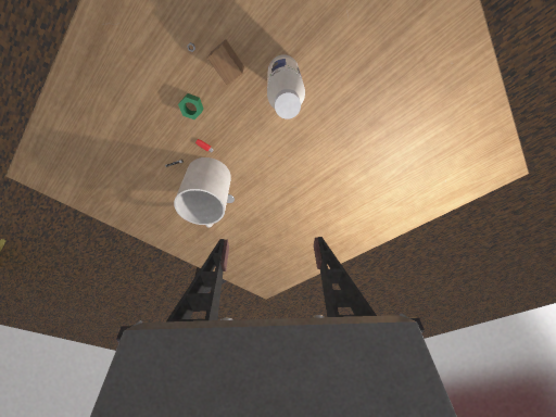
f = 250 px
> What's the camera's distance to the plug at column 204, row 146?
Around 18 inches.
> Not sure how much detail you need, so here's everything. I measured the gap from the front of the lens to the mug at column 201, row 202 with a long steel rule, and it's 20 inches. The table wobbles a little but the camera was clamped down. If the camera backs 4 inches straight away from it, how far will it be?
24 inches.
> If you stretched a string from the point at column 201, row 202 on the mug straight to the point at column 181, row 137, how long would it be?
Around 5.1 inches.
